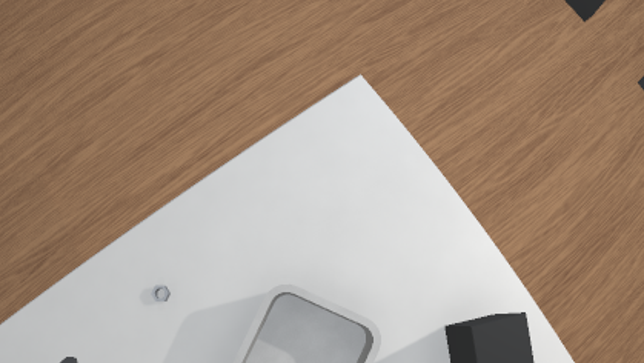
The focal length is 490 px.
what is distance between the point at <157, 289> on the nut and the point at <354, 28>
about 1.123 metres

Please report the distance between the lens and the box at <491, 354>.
about 0.388 metres

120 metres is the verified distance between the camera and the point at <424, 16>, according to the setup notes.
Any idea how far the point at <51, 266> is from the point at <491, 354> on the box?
about 1.178 metres

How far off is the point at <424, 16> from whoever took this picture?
It looks closer to 1.427 metres, so I'd double-check that 120 metres.

